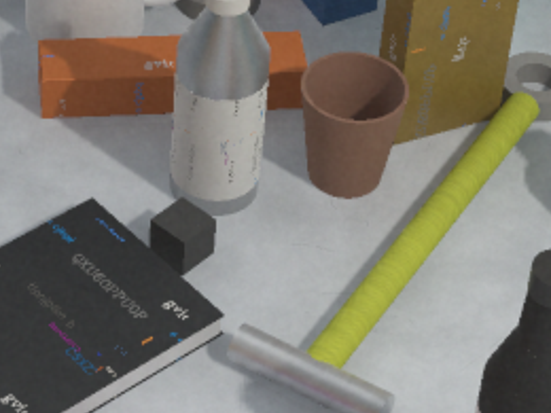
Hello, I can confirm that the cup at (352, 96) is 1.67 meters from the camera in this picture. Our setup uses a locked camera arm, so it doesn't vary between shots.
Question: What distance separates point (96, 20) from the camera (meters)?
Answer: ~1.72 meters.

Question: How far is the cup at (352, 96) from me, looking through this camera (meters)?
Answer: 1.67 meters.

